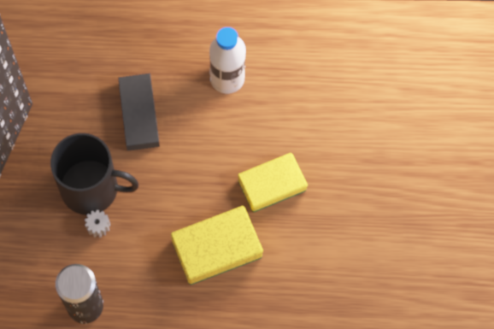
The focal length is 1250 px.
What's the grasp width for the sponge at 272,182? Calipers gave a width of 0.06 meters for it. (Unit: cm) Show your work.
Physical span = 6.0 cm, as given
There's nothing to calculate: the width is 6.0 cm.
